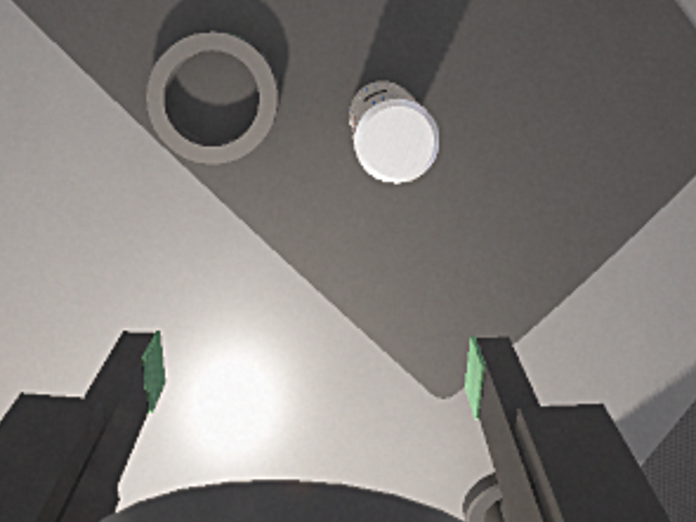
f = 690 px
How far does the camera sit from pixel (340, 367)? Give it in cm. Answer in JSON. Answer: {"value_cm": 62.5}
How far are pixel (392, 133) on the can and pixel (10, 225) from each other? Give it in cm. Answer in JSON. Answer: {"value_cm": 37}
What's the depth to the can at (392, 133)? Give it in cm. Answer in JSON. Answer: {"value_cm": 41.7}
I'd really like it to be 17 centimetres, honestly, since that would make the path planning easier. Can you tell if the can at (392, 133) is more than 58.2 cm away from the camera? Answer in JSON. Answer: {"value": false}
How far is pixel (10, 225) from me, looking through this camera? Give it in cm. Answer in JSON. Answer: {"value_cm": 57.2}
